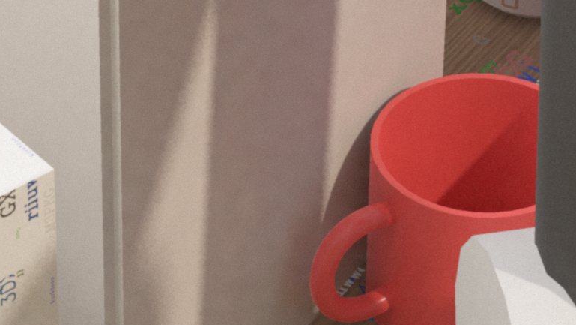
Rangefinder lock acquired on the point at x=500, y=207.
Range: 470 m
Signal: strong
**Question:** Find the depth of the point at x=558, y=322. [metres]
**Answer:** About 1.54 m.

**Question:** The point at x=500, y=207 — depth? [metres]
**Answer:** About 1.79 m, going by the photo. Is 470 m a typo?

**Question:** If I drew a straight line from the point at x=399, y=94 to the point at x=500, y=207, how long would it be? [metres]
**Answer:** About 0.07 m.

